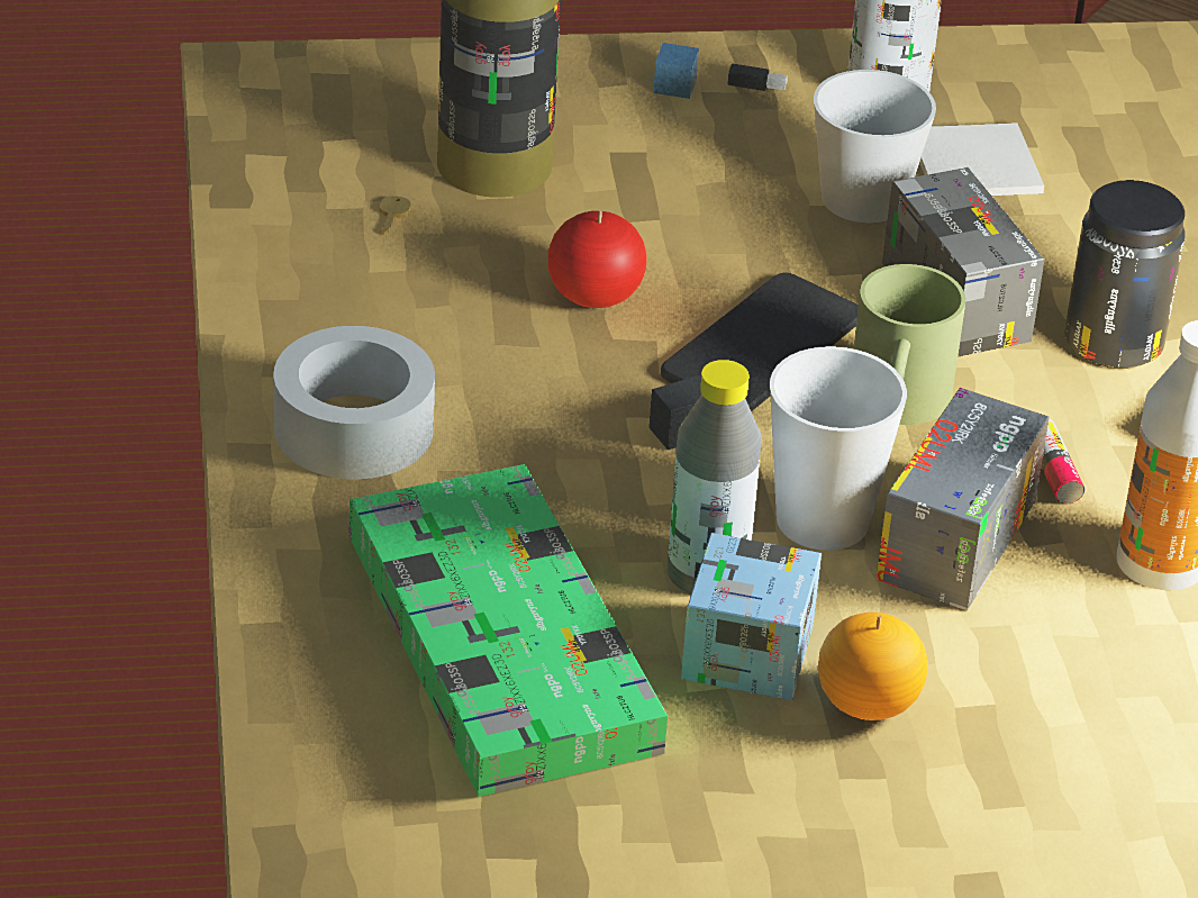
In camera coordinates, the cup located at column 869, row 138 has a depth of 2.62 m.
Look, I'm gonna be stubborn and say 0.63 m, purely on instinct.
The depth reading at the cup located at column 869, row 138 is 2.62 m.
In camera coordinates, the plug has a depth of 2.81 m.
